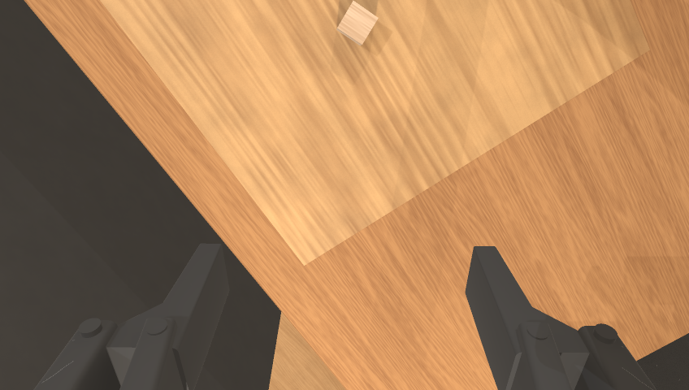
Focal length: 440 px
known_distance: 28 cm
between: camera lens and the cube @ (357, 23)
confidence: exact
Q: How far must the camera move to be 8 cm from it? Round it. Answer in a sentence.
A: That would be 20 cm.
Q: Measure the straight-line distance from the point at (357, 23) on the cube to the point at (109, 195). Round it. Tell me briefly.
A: Straight line: 52 cm.
